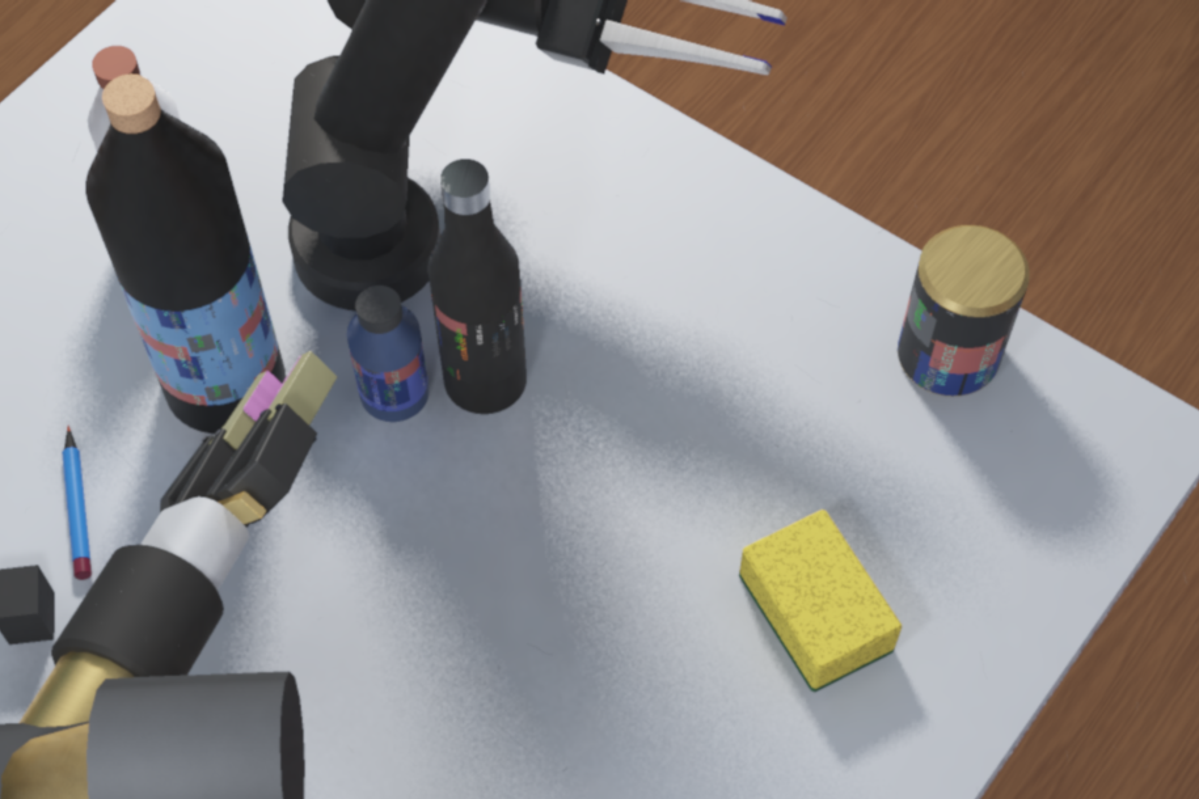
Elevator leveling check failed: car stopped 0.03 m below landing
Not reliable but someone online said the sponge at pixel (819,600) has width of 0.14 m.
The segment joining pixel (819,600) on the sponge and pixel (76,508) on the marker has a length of 0.51 m.
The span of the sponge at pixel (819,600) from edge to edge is 0.07 m.
